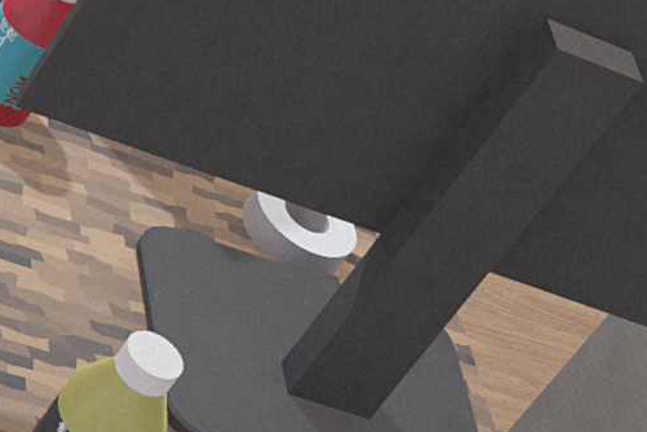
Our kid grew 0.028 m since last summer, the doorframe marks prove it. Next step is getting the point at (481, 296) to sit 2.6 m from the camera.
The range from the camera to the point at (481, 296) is 2.91 m.
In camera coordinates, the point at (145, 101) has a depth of 1.35 m.
